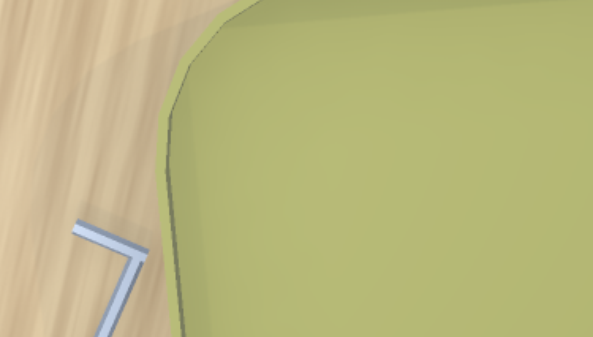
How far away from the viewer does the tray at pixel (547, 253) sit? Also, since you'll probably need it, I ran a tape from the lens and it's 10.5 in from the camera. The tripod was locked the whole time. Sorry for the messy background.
10.5 in
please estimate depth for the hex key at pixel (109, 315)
10.2 in
